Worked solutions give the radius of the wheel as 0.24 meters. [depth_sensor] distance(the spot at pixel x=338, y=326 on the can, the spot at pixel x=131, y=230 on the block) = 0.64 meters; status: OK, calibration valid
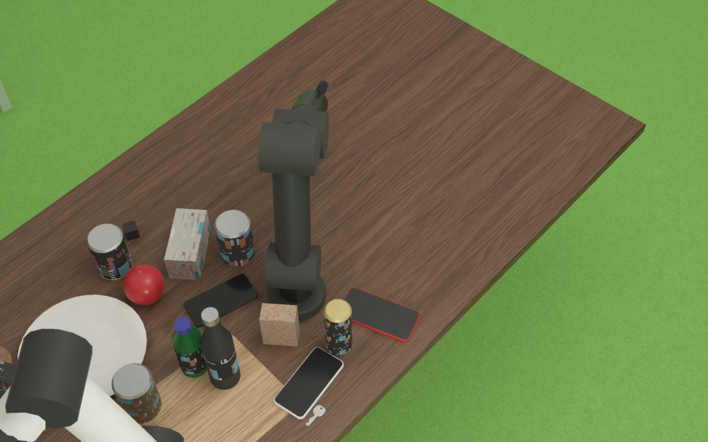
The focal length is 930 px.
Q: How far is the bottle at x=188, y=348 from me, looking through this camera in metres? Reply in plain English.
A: The camera is 2.04 meters from the bottle at x=188, y=348.
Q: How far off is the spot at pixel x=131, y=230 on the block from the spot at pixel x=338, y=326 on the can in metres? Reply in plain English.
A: Straight line: 0.64 meters.
